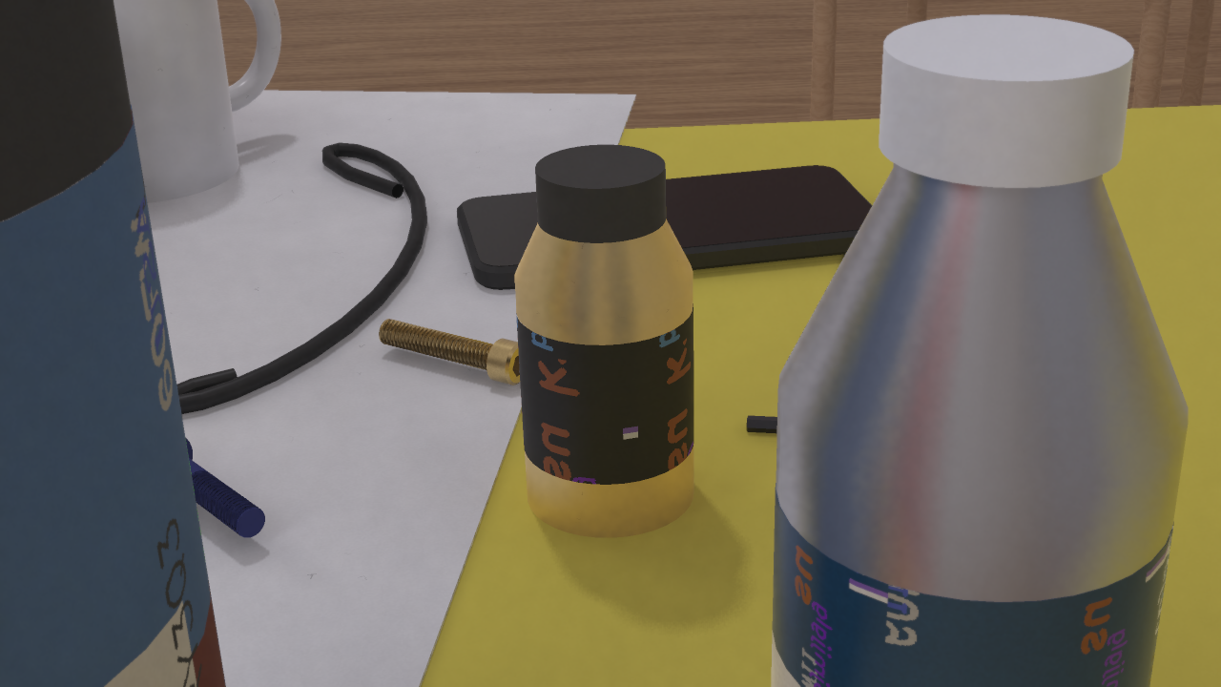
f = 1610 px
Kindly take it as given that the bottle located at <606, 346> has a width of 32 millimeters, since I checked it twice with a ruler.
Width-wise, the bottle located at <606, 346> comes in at 32 millimeters.
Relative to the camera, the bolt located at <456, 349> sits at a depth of 362 millimeters.
